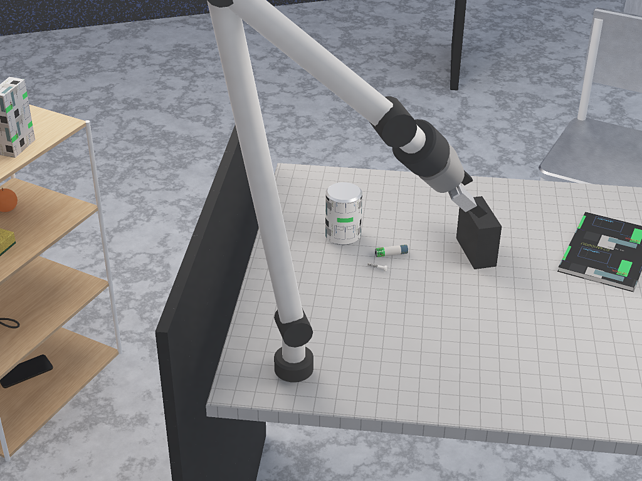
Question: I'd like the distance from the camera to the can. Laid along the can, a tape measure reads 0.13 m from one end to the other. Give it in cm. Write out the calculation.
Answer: Actual size = 13.0 cm (as stated)
Endpoints: (343, 244), (344, 182)
Size in pixels = √((344 - 343)² + (244 - 182)²) = 62 px
Focal length ≈ 1020 px
Distance = focal length × actual size / size in pixels = 1020 × 13.0 / 62 = 213.9 cm
